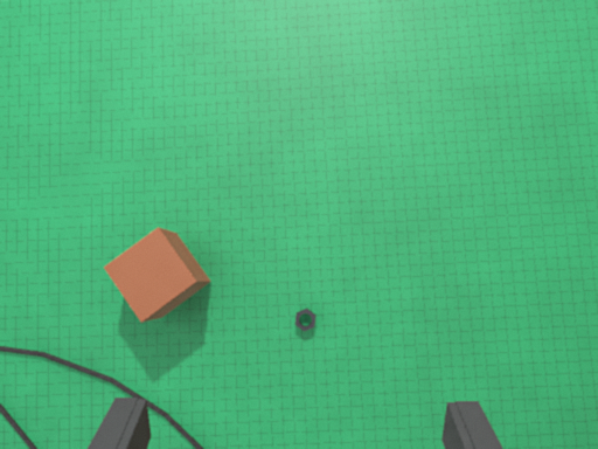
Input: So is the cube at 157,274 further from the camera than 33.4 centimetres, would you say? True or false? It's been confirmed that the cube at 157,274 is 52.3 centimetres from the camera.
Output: true
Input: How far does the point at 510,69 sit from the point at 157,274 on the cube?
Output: 46.6 centimetres
